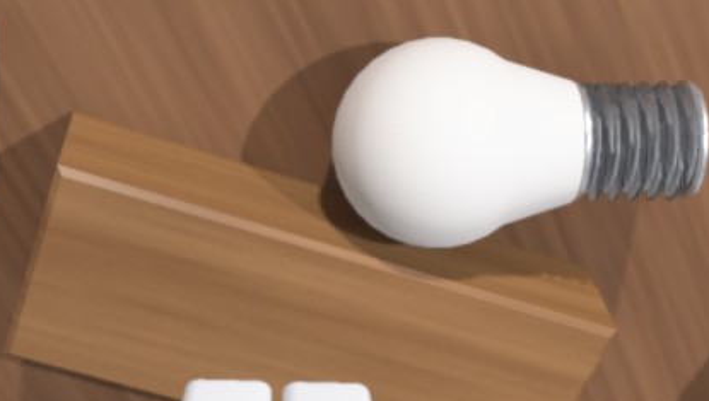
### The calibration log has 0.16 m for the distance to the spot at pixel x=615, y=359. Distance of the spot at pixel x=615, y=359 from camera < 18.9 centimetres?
yes

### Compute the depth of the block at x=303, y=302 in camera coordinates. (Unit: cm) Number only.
13.5

